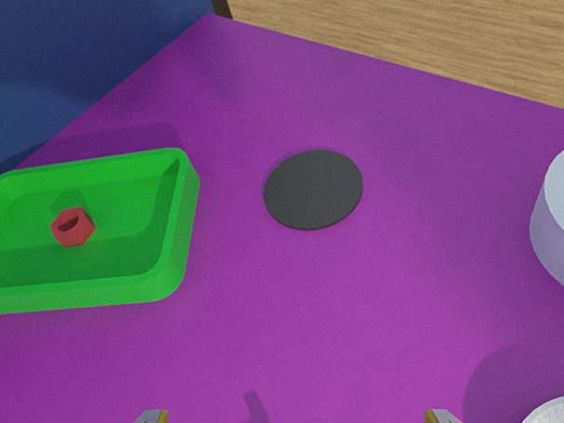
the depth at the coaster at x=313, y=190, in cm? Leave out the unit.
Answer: 40.2
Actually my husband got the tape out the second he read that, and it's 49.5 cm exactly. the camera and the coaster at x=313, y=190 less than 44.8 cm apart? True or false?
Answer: false
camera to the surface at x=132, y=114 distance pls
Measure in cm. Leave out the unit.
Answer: 65.6
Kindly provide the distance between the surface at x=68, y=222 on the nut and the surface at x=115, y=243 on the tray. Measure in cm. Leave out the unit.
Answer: 7
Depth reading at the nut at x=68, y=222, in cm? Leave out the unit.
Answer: 53.4
